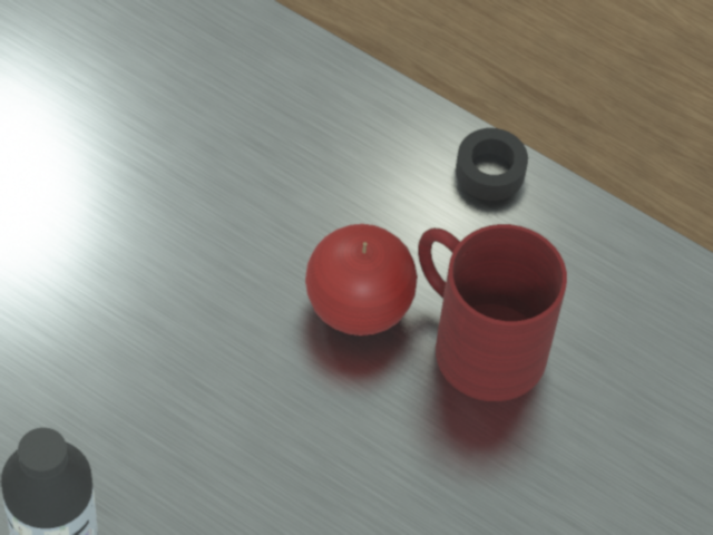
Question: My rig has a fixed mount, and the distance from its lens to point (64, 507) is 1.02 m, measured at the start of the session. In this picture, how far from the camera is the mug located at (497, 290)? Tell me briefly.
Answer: 1.16 m from the camera.

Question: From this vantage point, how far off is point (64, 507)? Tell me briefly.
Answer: 1.02 m.

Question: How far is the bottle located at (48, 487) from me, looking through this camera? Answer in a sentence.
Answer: That's 1.01 m.

